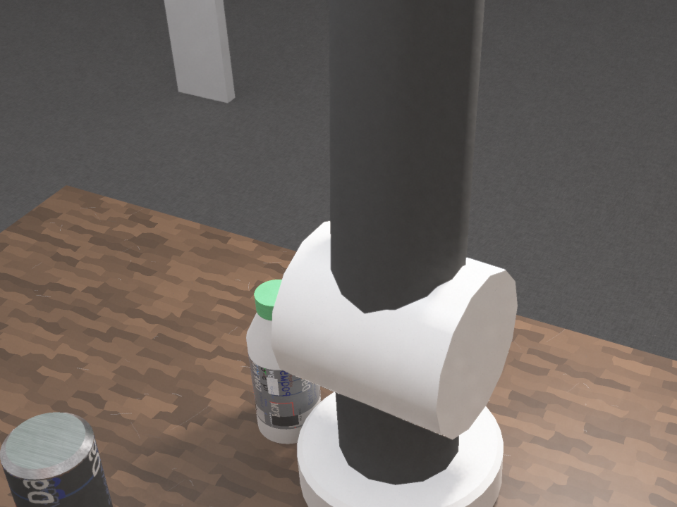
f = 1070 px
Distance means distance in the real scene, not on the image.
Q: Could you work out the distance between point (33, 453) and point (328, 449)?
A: Approximately 20.9 cm.
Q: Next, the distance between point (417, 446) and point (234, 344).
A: Approximately 24.6 cm.
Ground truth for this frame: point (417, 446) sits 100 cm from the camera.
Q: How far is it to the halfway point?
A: 50 cm.
